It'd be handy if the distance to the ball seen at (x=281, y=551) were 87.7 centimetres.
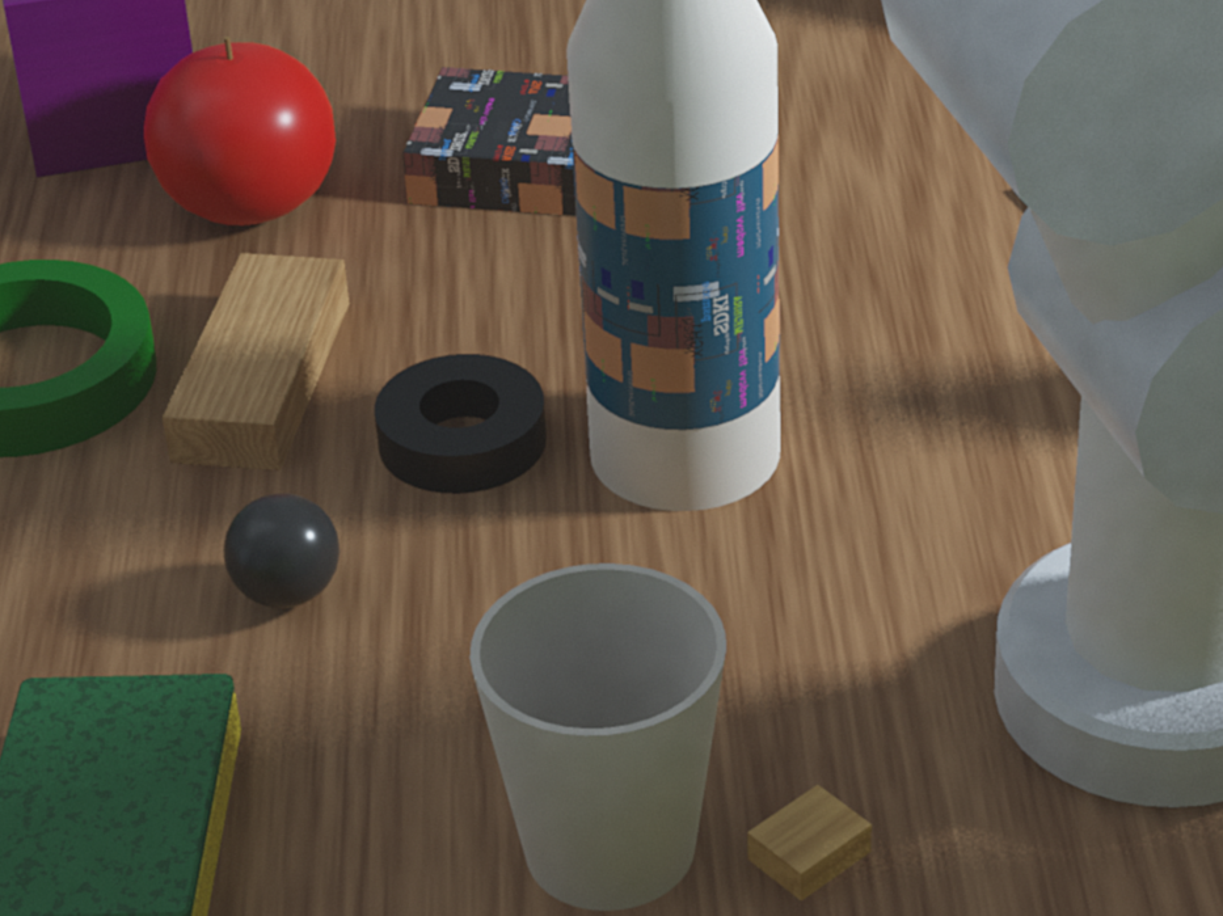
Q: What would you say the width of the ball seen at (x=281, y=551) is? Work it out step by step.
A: Depth ~ 105.1 cm
Edge pixels: (241, 591), (323, 509)
Span in pixels = sqrt((323 - 241)**2 + (591 - 509)**2) = 116 px
Focal length ~ 2850 px
Physical span = depth * span in pixels / focal length = 105.1 * 116 / 2850 = 4.3 cm
